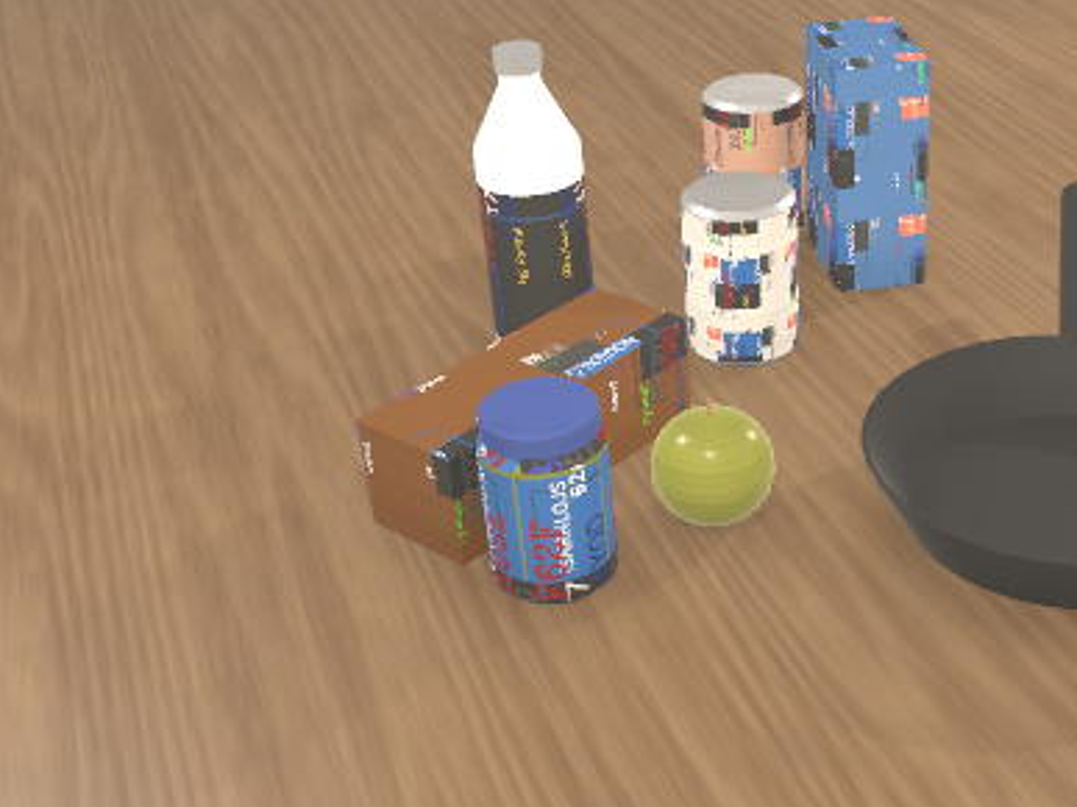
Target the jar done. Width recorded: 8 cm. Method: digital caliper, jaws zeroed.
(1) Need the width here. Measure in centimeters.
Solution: 8 cm
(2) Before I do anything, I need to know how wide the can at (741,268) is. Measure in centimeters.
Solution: 8.8 cm
